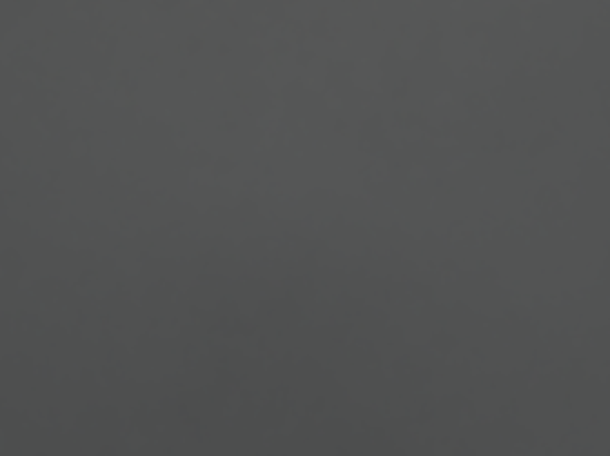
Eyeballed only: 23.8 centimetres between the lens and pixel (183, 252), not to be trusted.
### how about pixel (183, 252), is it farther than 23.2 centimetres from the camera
yep

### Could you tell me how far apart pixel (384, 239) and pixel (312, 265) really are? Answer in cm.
2 centimetres

